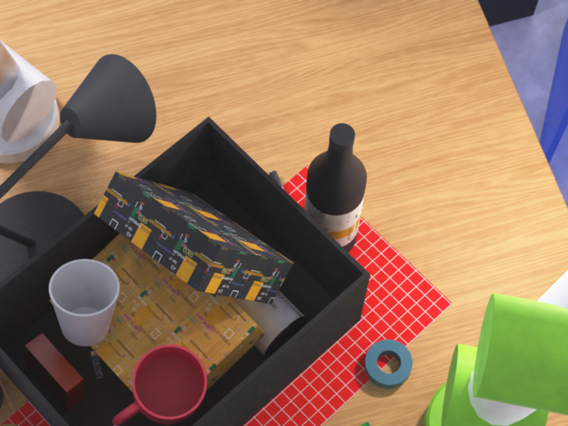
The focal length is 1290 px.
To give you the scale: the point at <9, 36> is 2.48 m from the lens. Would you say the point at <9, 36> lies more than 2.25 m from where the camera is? yes
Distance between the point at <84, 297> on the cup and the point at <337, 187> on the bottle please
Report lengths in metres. 0.45 m
